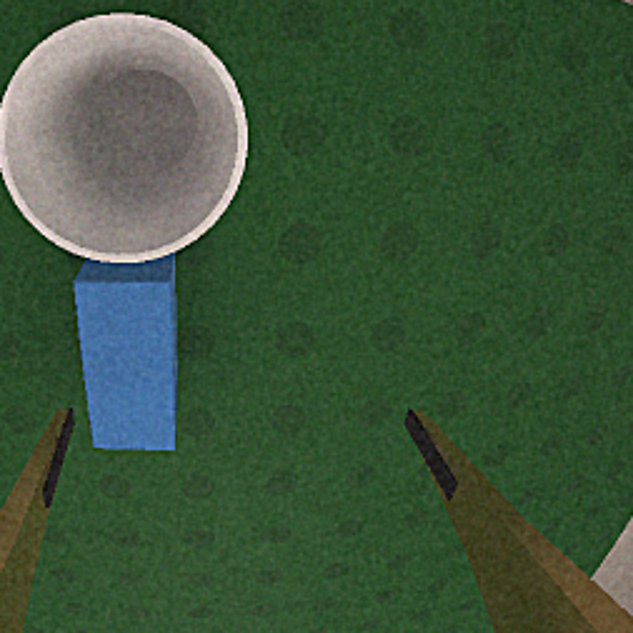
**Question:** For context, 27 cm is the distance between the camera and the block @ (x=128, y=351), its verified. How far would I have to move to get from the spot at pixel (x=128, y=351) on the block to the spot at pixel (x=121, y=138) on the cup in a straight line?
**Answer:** I get 12.7 cm.

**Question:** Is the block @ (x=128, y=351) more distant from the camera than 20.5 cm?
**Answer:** Yep

